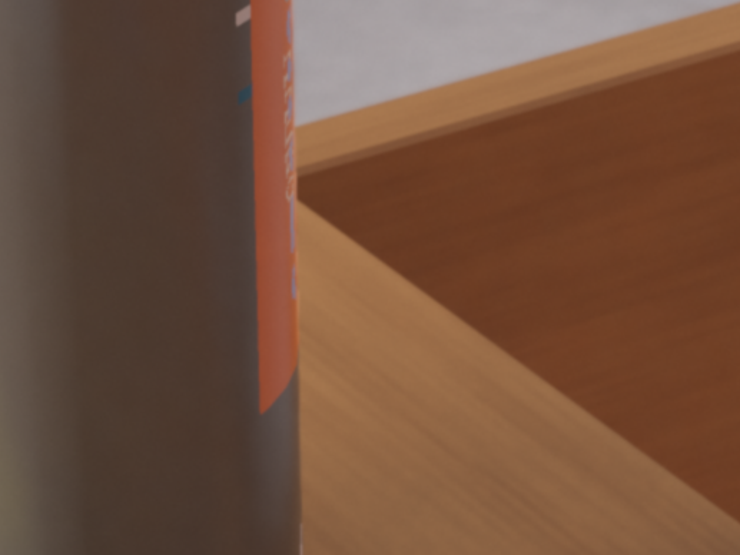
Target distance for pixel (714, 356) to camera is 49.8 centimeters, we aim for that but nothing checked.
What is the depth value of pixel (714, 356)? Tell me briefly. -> It's 63.9 centimeters away.
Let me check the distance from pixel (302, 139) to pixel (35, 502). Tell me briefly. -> About 21.4 centimeters, straight-line.
